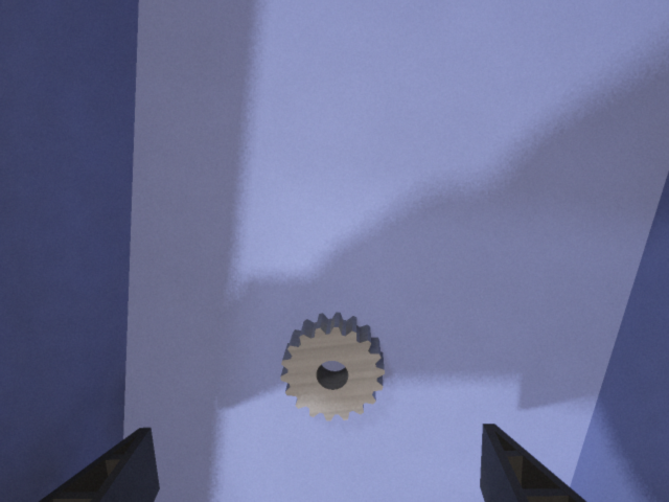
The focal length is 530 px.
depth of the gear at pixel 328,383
0.135 m.
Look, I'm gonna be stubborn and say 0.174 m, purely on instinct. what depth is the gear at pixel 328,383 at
0.135 m.
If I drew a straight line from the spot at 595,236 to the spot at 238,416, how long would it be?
0.105 m.
